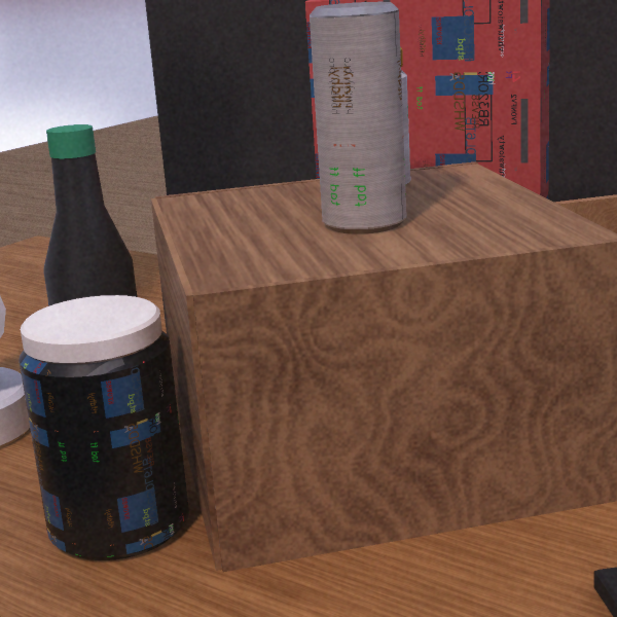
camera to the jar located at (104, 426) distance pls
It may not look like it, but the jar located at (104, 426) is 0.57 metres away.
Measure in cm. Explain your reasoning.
Depth ≈ 57.0 cm (given)
No estimate is needed, so the answer is 57.0 cm.
